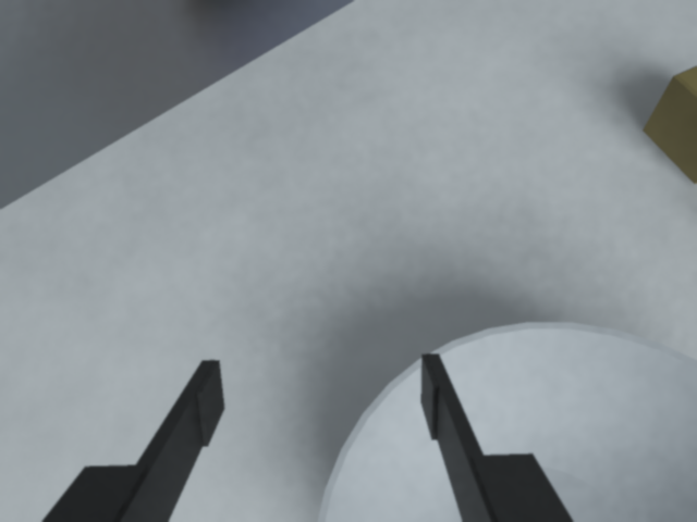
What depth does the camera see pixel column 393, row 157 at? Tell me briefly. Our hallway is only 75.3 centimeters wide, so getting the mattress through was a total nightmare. The camera is separated from pixel column 393, row 157 by 32.2 centimeters.
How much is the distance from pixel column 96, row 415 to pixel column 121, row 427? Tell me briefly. Between pixel column 96, row 415 and pixel column 121, row 427, the distance is 2.1 centimeters.
